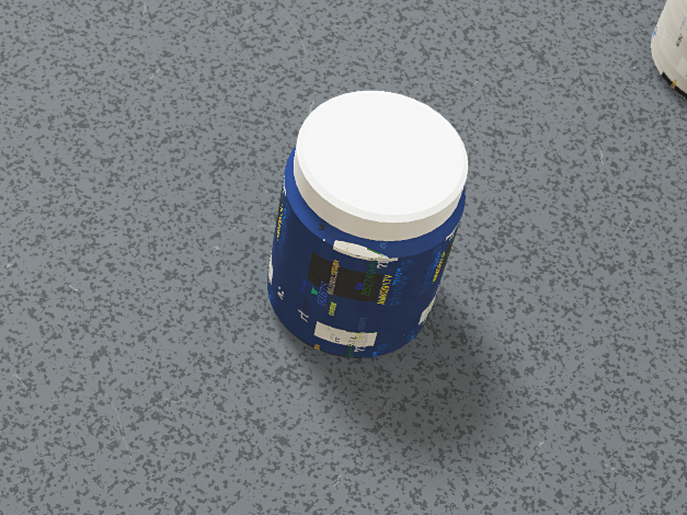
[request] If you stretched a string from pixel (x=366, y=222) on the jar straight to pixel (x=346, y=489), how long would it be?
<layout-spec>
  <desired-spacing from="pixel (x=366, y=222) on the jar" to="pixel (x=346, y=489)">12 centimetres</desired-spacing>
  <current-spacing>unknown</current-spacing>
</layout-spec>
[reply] 10.8 centimetres
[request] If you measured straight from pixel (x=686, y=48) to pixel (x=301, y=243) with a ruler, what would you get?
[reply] 24.9 centimetres
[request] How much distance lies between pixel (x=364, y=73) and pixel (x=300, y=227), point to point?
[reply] 17.3 centimetres
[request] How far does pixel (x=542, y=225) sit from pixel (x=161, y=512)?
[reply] 22.3 centimetres
